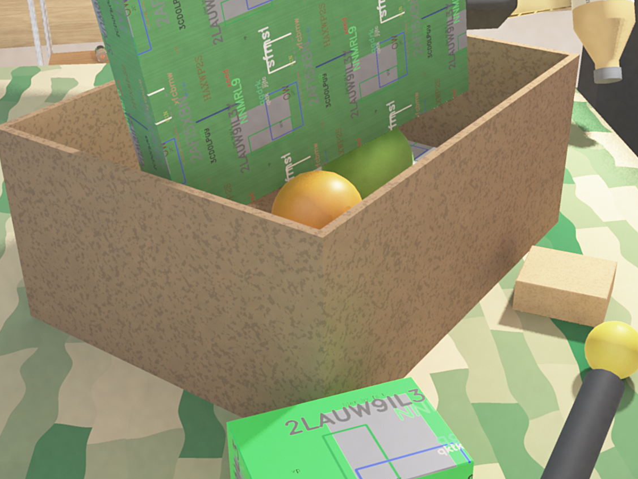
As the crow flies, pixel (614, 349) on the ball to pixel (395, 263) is 17.8 cm.
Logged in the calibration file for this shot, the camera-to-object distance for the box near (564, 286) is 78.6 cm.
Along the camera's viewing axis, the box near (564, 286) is 78.6 cm out.
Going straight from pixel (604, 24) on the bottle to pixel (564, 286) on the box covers 42.2 cm.
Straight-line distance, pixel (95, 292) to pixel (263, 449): 23.8 cm.
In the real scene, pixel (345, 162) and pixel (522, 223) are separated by 18.5 cm, point to point.
